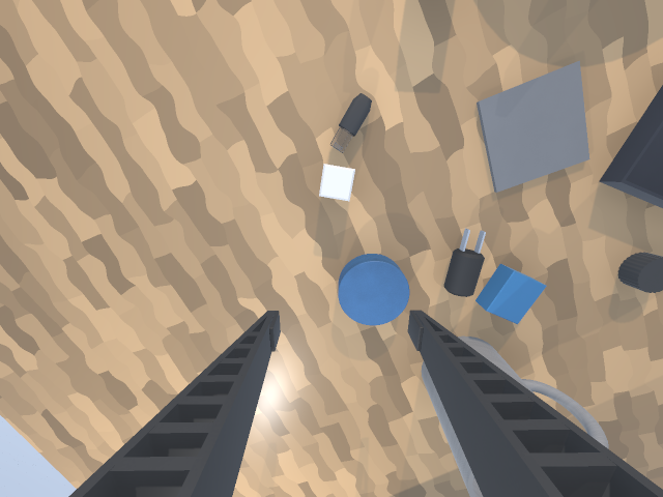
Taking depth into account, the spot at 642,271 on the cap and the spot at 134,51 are 17.2 in apart.
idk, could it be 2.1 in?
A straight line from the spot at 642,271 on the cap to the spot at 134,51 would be 17.2 in long.
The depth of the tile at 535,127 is 7.5 in.
